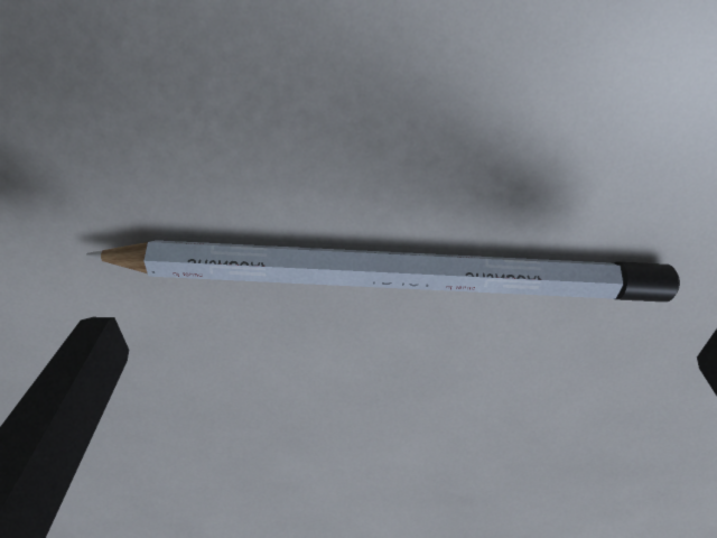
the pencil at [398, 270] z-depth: 113 millimeters.
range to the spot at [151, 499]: 202 millimeters.
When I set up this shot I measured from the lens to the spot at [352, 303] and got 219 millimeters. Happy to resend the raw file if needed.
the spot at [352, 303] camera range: 219 millimeters.
